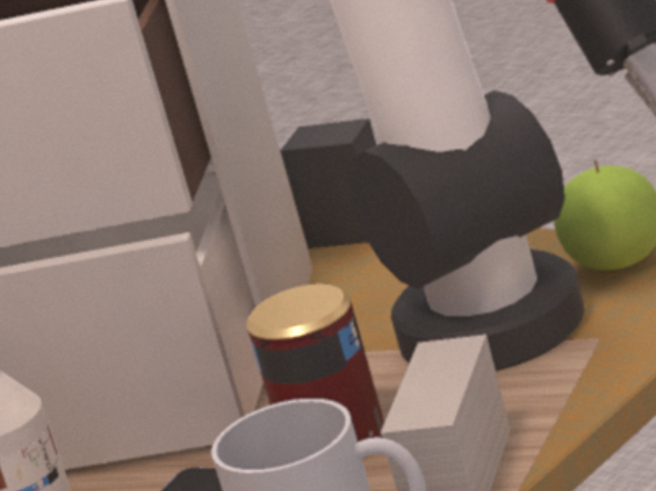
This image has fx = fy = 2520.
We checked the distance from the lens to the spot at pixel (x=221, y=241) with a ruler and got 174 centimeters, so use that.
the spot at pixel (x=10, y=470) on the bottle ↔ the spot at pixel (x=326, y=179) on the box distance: 47 centimeters.
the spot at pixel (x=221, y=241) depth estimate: 174 centimeters.
